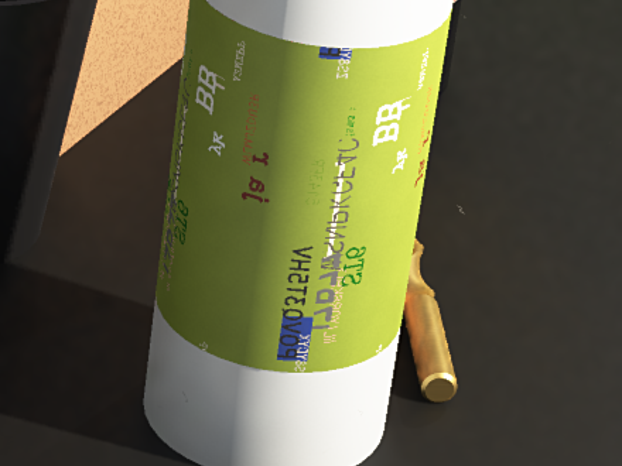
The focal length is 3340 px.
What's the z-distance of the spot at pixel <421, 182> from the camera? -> 99.5 cm.
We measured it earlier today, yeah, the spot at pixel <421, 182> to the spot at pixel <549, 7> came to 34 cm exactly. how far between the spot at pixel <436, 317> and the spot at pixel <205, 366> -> 11.4 cm.
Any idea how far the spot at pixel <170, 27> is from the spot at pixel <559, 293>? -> 19.2 cm.
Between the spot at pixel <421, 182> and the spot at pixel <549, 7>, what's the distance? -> 34 cm.
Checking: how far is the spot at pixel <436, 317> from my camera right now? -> 109.6 cm.
